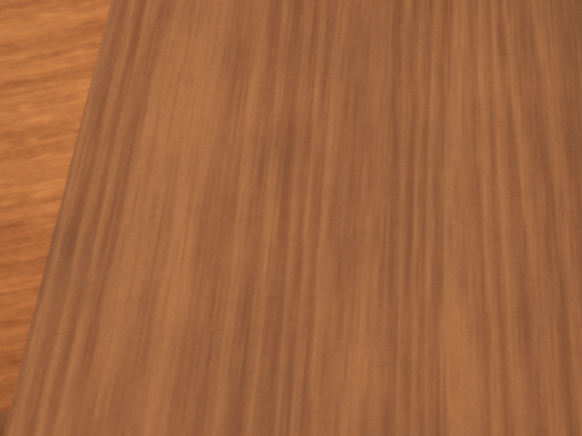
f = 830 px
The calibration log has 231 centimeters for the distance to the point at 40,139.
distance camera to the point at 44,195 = 223 centimeters
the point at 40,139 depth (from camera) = 231 centimeters
